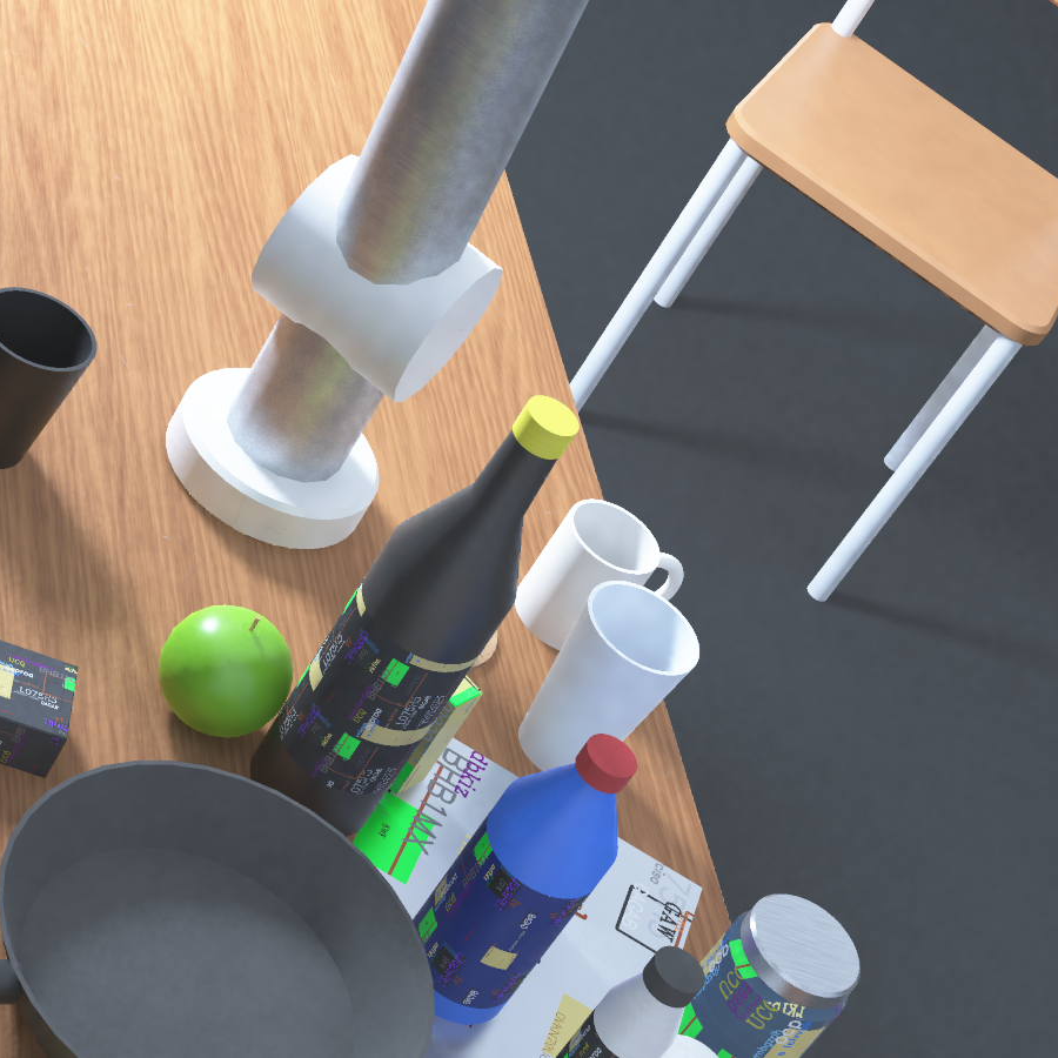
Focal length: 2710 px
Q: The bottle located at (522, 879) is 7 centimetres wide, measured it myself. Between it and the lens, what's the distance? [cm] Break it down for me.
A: Physical size = 7.0 cm, as given
Opposite edges: (472, 836), (575, 913)
Size in the image = √((575 − 472)² + (913 − 836)²) = 129 px
Distance = focal length × physical size ÷ size in the image = 2710 × 7.0 ÷ 129 = 147.1 cm
